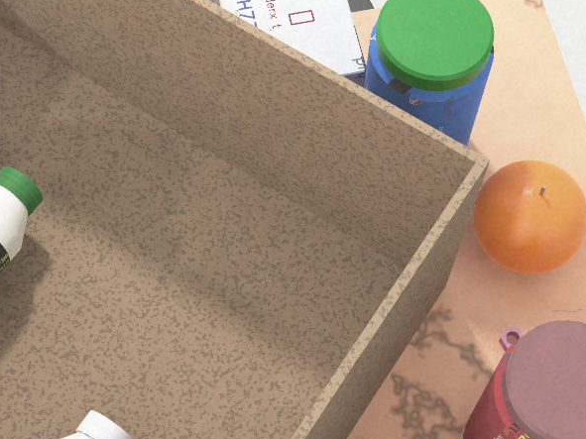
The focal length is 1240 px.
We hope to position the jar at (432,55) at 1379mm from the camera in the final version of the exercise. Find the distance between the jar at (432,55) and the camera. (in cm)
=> Somewhere near 67.3 cm.
